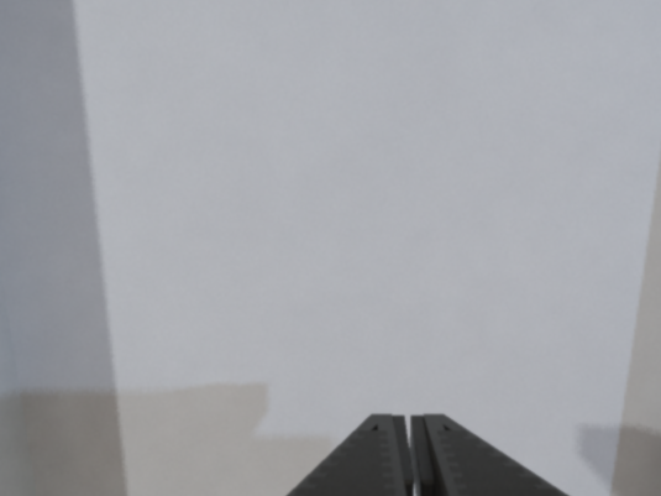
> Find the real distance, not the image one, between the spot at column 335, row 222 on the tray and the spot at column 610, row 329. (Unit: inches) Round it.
About 3 inches
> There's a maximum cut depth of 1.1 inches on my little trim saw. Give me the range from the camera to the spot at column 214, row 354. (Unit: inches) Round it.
About 7 inches
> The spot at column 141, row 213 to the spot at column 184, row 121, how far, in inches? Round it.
About 1 inch
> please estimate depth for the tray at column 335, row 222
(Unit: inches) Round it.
About 7 inches
